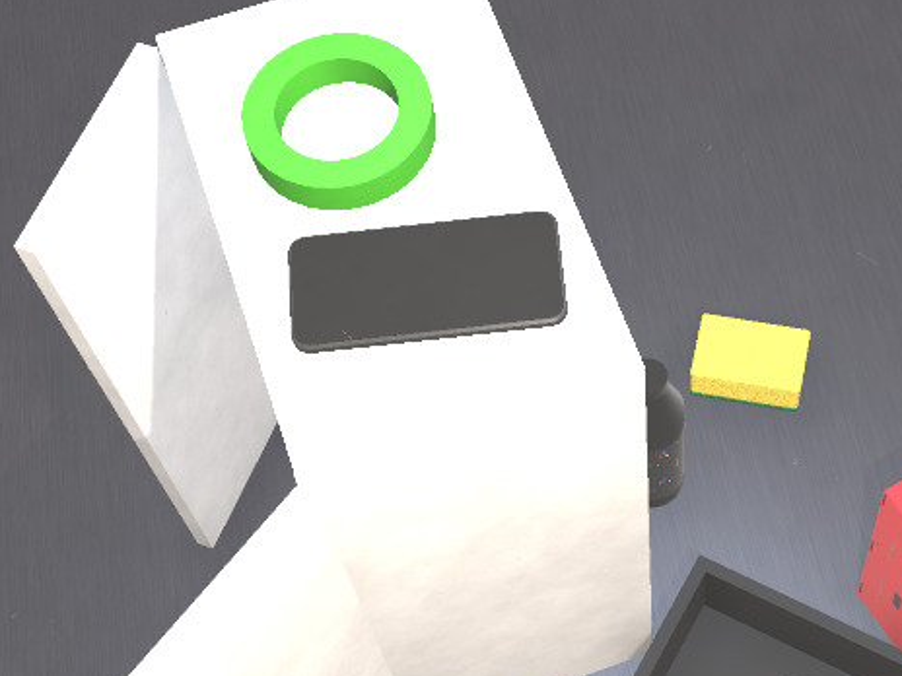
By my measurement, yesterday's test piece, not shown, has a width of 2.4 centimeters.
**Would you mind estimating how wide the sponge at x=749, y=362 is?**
approx. 9.4 centimeters

